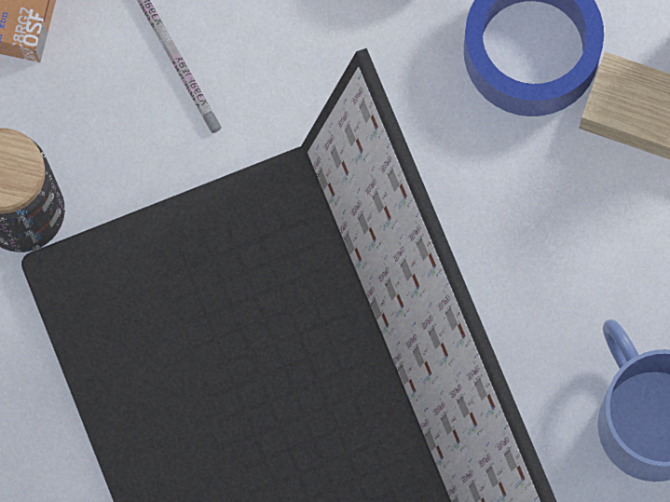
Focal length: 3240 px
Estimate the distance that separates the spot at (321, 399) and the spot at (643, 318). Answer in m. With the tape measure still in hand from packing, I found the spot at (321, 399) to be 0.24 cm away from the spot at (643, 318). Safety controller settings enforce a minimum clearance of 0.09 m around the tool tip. About 0.24 m, going by the photo. Is 0.24 cm a typo?
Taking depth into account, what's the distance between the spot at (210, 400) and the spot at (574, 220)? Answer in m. 0.3 m
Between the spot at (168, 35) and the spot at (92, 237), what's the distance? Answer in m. 0.16 m
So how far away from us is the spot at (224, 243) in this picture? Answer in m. 2.36 m
